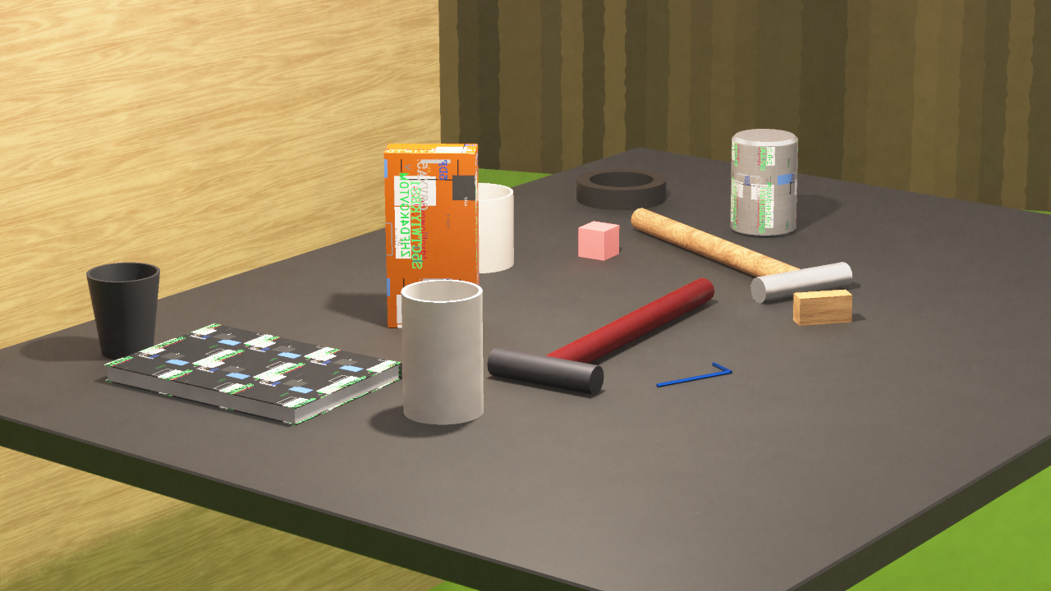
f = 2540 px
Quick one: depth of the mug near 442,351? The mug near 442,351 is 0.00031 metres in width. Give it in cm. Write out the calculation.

0.00031 metres can't be right, so I'll go by the picture.
Physical size ≈ 7.0 cm
Edges: (403, 352), (482, 351)
Size in the image = √((482 − 403)² + (352 − 351)²) = 79 px
Depth = focal length × physical size ÷ size in the image = 2540 × 7.0 ÷ 79 = 225.1 cm
